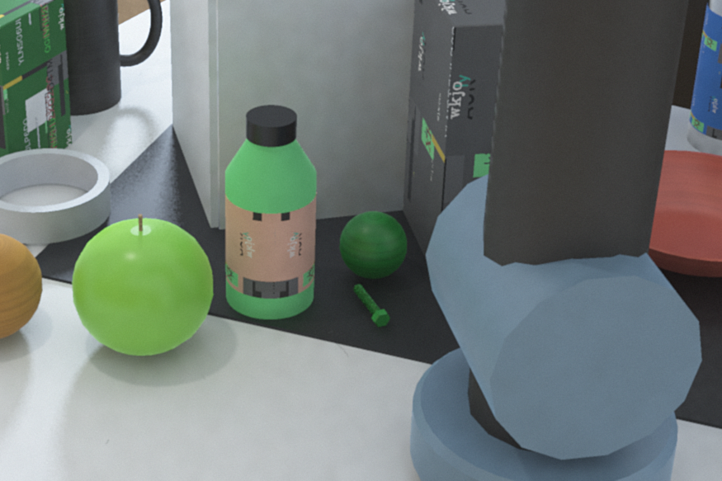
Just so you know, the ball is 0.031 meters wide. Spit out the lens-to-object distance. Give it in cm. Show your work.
Real span = 3.1 cm (as stated)
Edge pixels: (340, 245), (406, 245)
Span in the image = 406 - 340 = 66 px
Focal length ~ 1460 px
Distance = focal length * real span / span in the image = 1460 * 3.1 / 66 = 68.6 cm
